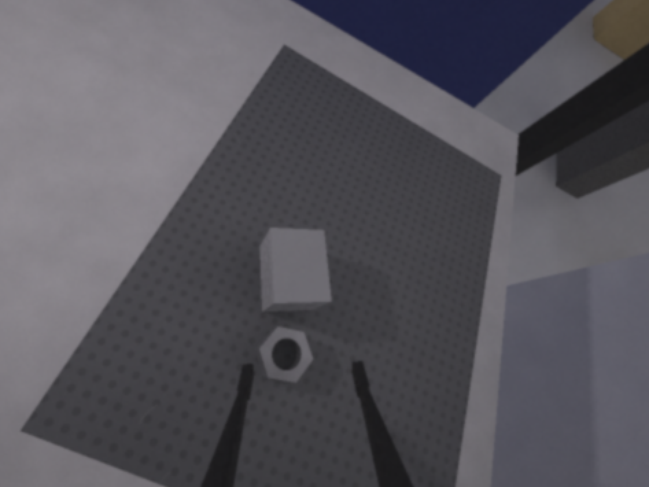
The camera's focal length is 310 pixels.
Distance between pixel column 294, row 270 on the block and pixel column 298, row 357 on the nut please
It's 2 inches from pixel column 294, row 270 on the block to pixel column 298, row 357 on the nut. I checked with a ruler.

2 inches

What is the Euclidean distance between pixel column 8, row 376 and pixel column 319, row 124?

Roughly 9.5 inches

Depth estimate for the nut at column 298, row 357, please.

Roughly 7 inches

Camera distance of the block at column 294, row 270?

Roughly 6.6 inches

